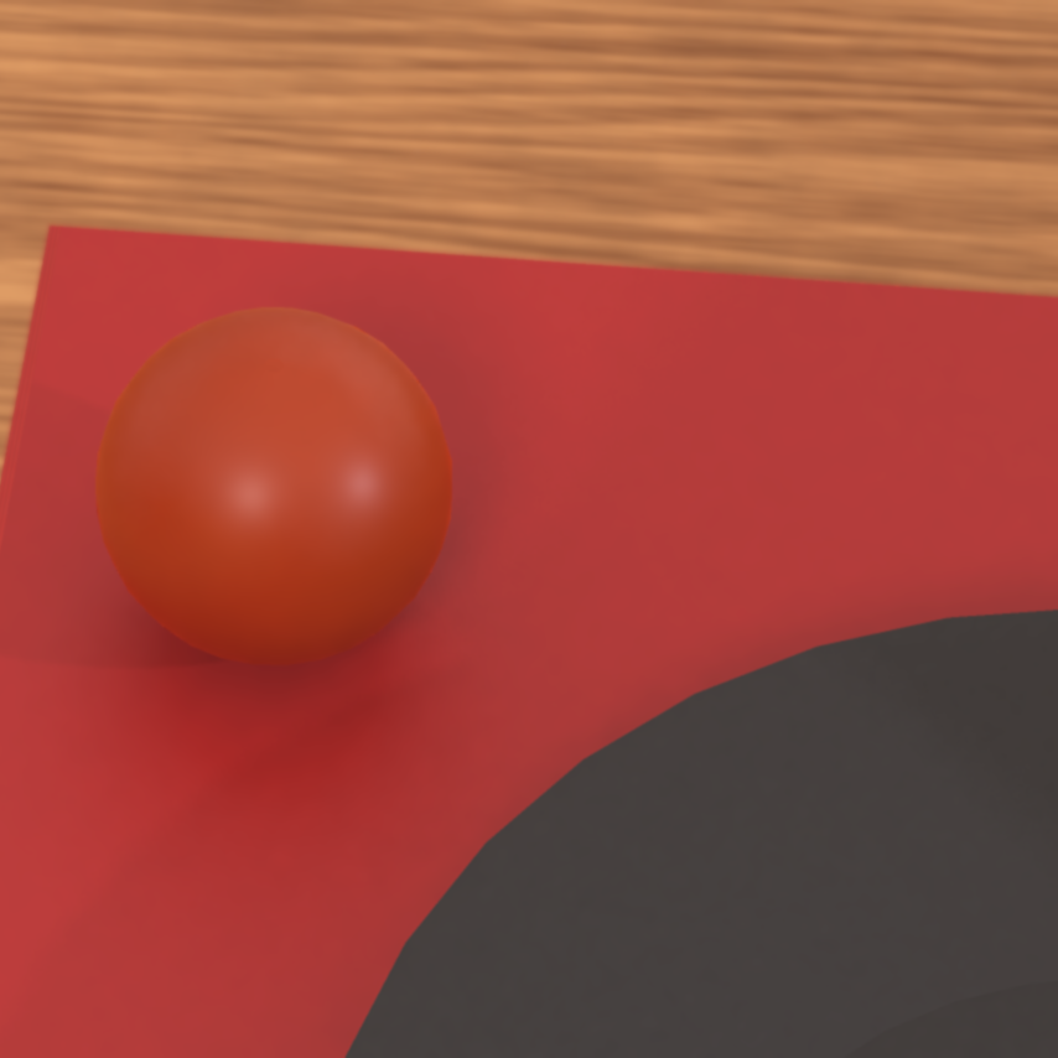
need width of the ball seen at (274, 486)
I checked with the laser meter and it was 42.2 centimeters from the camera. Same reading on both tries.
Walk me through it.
Depth = 42.2 cm (from the question)
Endpoints: (96, 486), (451, 486)
Apparent size = 451 - 96 = 355 px
Focal length: about 3850 px
Physical size = depth * apparent size / focal length = 42.2 * 355 / 3850 = 3.9 cm
